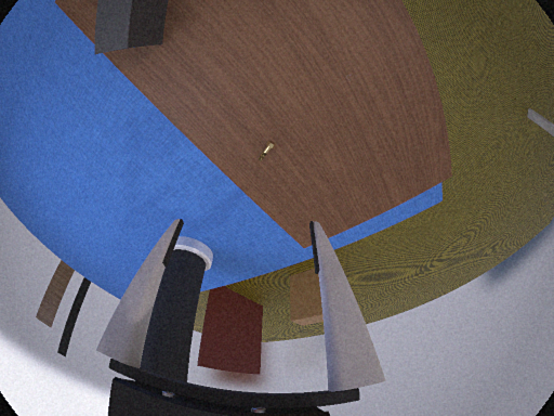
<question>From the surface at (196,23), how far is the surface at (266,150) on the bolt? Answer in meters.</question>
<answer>about 0.154 m</answer>
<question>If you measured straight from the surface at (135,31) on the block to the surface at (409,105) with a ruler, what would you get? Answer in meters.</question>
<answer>about 0.269 m</answer>
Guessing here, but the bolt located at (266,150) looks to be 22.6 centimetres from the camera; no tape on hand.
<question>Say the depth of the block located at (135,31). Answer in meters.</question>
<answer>about 0.091 m</answer>
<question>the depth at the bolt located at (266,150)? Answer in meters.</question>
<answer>about 0.215 m</answer>
